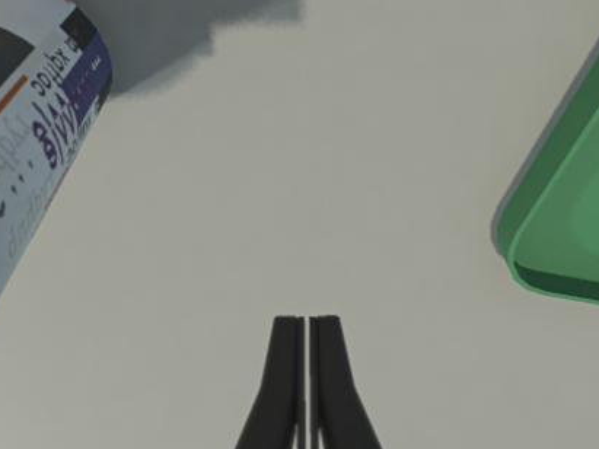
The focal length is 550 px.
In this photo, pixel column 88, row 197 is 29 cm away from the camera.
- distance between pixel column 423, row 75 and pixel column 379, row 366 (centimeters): 21.7
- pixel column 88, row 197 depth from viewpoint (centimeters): 29
